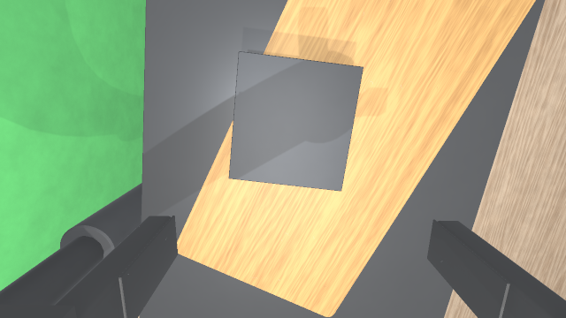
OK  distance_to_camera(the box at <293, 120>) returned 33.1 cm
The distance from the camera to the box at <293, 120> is 33.1 cm.
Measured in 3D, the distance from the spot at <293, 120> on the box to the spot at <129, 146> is 74.1 cm.
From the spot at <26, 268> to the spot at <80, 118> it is 32.6 cm.
